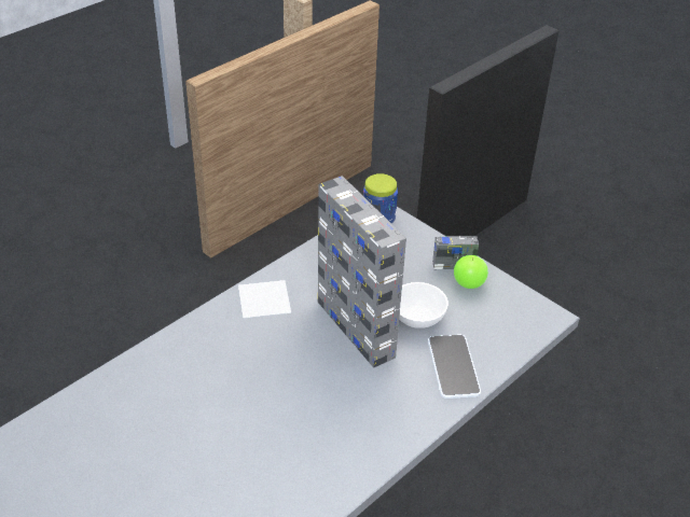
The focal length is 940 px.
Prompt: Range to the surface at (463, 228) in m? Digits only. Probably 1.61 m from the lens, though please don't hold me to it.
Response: 3.38

